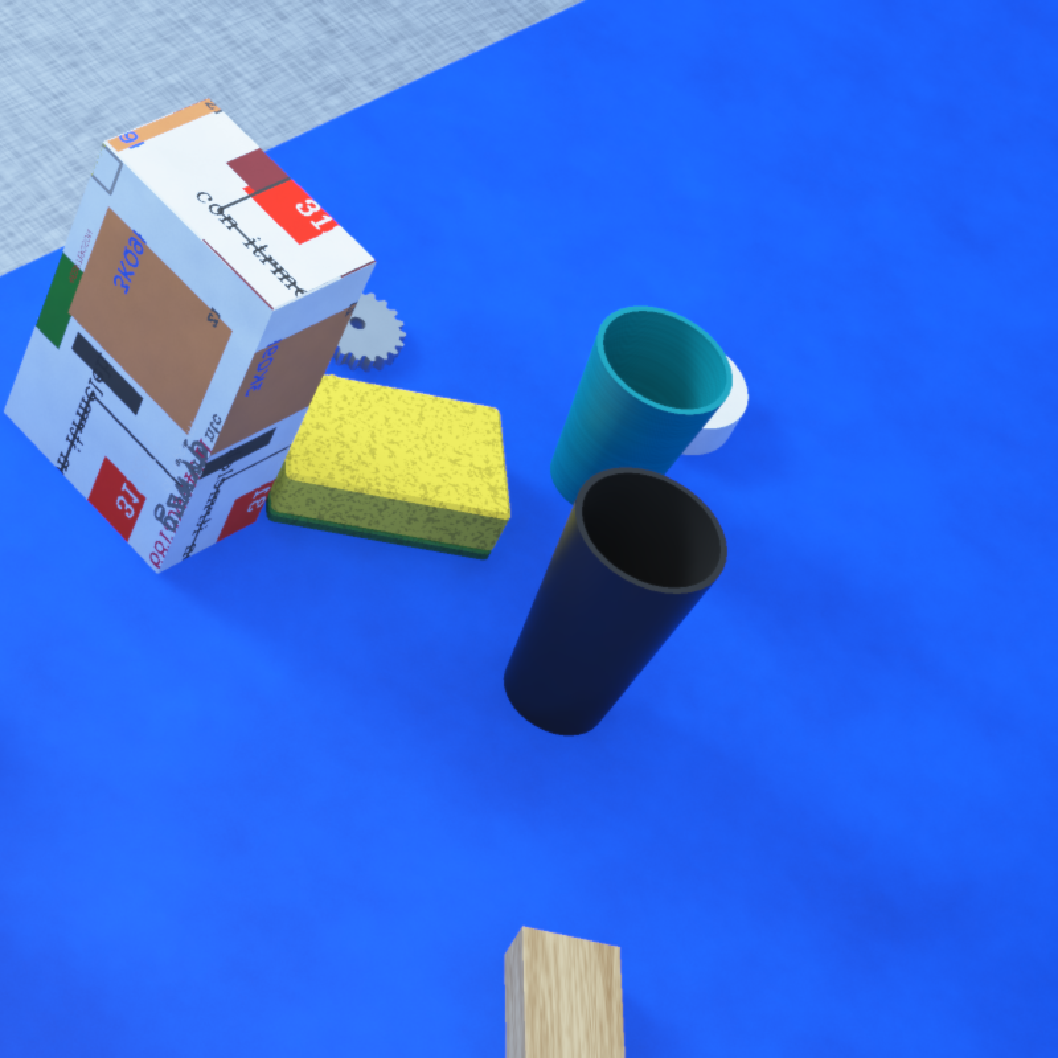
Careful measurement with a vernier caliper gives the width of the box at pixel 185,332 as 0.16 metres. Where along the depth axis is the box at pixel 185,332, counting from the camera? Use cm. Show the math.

Physical span ≈ 16.0 cm (as stated)
Edge pixels: (54, 276), (313, 396)
Span in the image = √((313 - 54)² + (396 - 276)²) = 285 px
Focal length ≈ 3400 px
Depth = focal length · physical span / span in the image = 3400 · 16.0 / 285 = 190.9 cm
